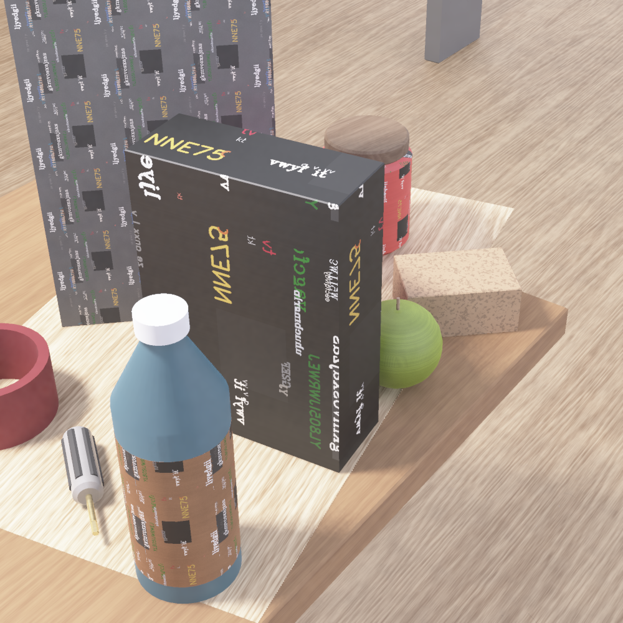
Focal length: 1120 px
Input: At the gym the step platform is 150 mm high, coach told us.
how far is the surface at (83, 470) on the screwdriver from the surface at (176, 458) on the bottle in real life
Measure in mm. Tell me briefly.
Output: It's about 159 mm.
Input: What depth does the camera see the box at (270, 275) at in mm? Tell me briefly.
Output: Depth: 714 mm.
